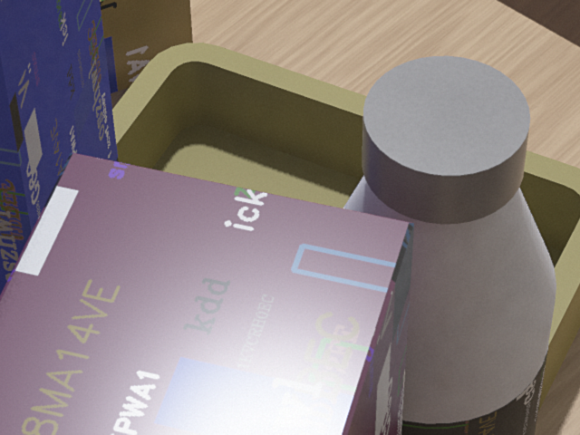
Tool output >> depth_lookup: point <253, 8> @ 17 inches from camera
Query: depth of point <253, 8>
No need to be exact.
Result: 17 inches
